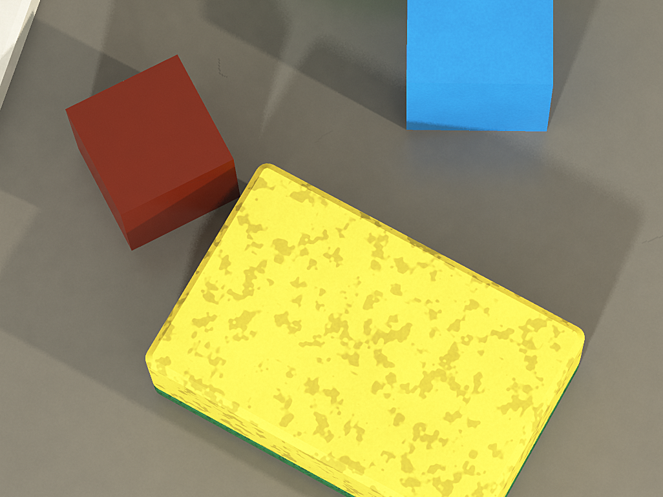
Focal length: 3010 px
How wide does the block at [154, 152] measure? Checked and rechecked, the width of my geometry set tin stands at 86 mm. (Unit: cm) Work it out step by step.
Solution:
Depth ≈ 81.1 cm
Opposite edges: (96, 181), (213, 122)
Size in pixels = sqrt((213 - 96)^2 + (181 - 122)^2) = 131 px
Real size = depth * size in pixels / focal length = 81.1 * 131 / 3010 = 3.5 cm
